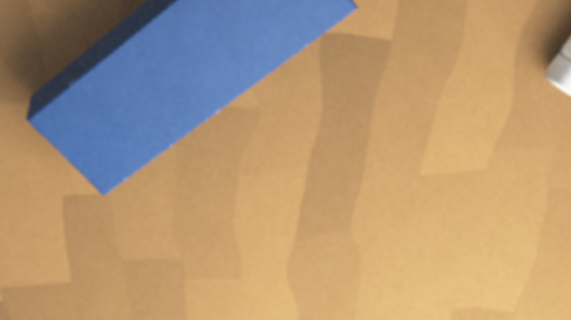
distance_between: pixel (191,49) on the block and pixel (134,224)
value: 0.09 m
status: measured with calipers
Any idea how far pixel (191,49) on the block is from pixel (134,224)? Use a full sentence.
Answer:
In the real scene, pixel (191,49) on the block and pixel (134,224) are separated by 0.09 m, point to point.
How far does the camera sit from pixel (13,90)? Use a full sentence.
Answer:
Relative to the camera, pixel (13,90) sits at a depth of 0.29 m.
